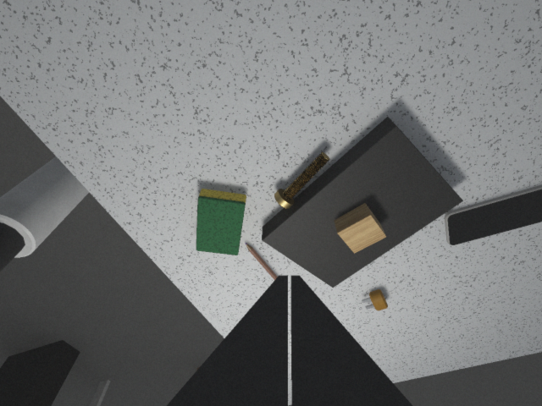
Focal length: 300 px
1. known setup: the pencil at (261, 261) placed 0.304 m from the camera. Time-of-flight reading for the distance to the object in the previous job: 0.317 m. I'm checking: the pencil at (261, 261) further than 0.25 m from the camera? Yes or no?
Yes
